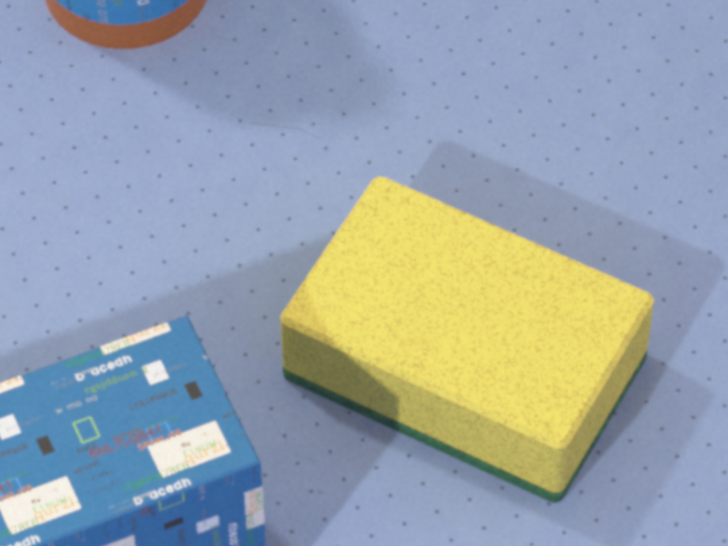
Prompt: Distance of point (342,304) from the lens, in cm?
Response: The depth is 113.3 cm.

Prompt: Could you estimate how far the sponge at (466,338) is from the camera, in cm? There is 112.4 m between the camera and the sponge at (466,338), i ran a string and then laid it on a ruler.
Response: It looks closer to 112.4 cm, so I'd double-check that 112.4 m.

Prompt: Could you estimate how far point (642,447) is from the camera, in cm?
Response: 114.4 cm from the camera.

